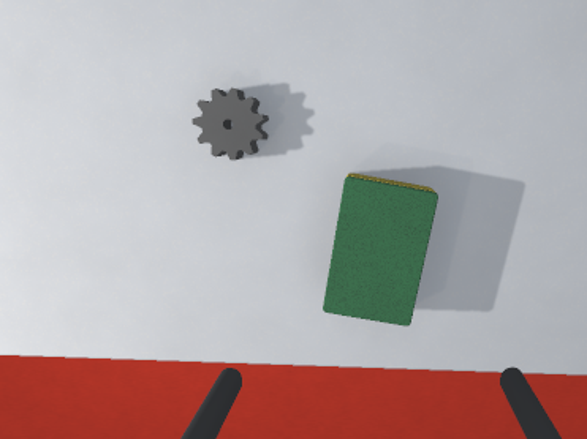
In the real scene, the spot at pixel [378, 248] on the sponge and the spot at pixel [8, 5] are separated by 33 cm, point to point.
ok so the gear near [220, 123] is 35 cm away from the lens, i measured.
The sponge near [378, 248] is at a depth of 33 cm.
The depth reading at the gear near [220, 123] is 35 cm.
